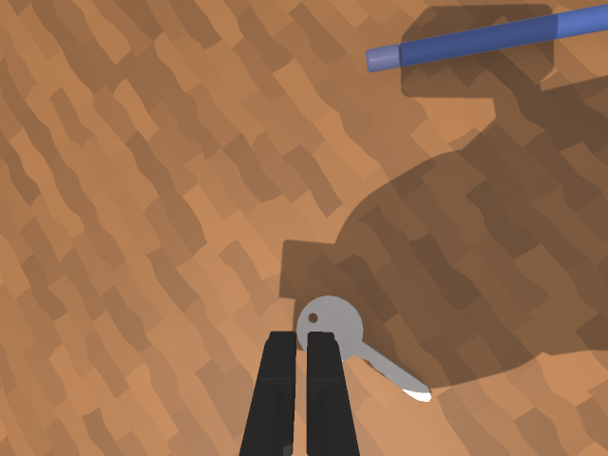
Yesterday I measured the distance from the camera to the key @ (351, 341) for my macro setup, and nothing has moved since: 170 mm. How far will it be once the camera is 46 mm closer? 124 mm
